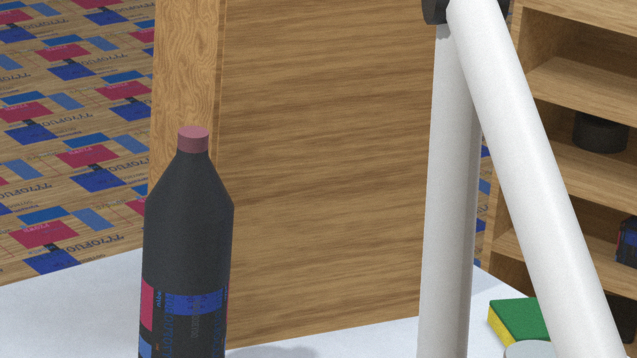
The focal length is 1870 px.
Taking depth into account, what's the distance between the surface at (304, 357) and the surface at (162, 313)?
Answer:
25 centimeters.
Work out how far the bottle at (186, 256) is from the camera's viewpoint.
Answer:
181 centimeters.
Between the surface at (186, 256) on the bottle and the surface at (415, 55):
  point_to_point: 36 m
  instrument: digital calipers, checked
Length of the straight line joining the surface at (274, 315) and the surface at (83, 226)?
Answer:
188 centimeters.
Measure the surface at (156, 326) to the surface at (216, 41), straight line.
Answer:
29 centimeters.
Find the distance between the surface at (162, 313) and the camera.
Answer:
184 centimeters.
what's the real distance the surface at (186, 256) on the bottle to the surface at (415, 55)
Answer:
Roughly 36 centimeters. The 36 m figure must have the wrong number or unit.
